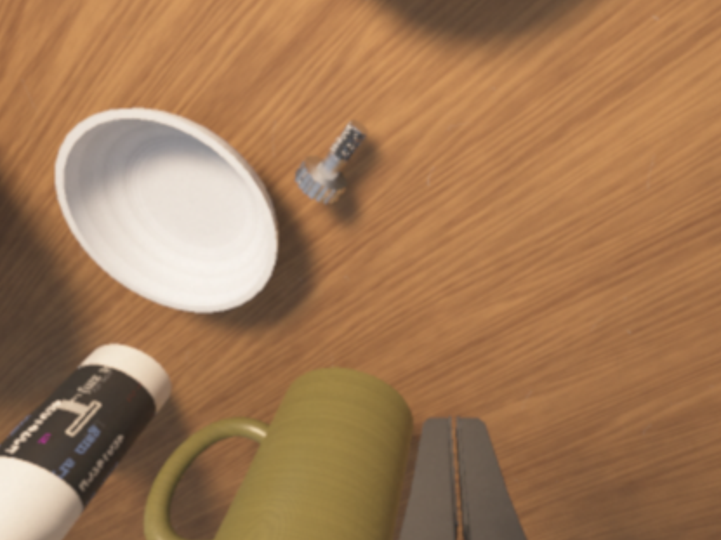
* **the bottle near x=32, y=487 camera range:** 23 centimeters
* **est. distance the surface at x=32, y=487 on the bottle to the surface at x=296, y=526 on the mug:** 12 centimeters
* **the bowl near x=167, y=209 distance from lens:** 23 centimeters
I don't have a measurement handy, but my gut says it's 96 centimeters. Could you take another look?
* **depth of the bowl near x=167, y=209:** 23 centimeters
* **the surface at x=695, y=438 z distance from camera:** 23 centimeters
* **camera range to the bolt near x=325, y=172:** 19 centimeters
